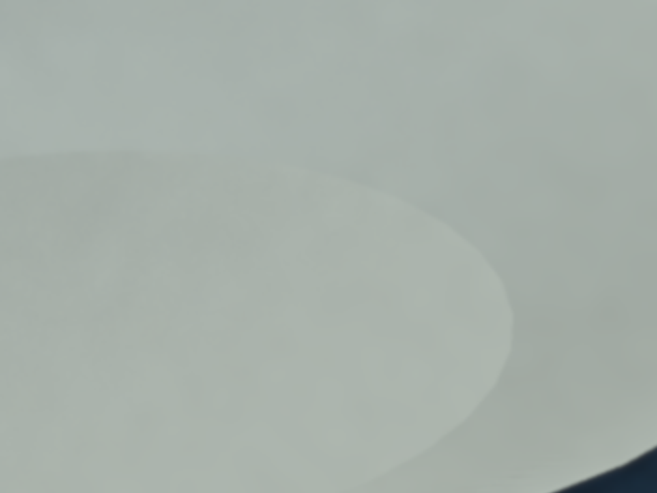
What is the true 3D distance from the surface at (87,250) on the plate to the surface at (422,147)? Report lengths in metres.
About 0.041 m

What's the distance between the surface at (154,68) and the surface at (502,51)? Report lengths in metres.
About 0.041 m

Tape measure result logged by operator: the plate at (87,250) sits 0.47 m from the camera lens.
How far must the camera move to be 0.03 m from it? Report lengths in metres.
0.44 m

